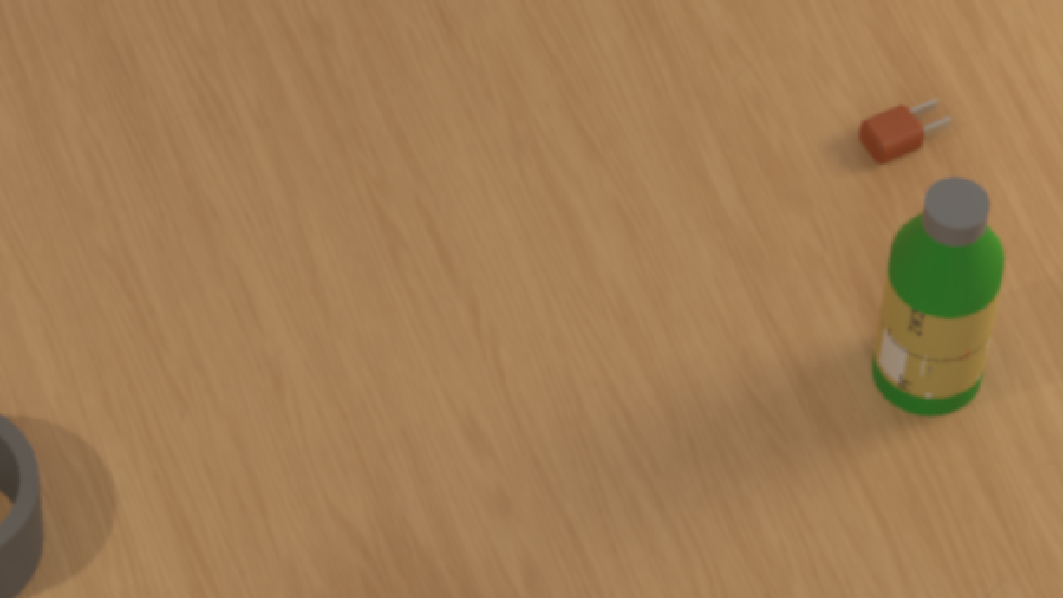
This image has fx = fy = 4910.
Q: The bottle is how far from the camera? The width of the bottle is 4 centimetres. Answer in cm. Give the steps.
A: True span = 4.0 cm (given)
Opposite edges: (885, 286), (995, 306)
Span in pixels = √((995 - 885)² + (306 - 286)²) = 112 px
Distance = focal length · true span / span in pixels = 4910 · 4.0 / 112 = 175.4 cm
